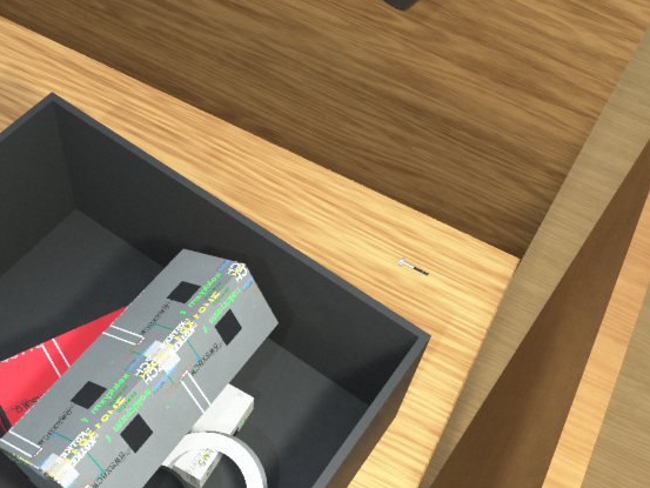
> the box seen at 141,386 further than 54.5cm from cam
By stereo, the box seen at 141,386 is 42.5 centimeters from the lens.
no
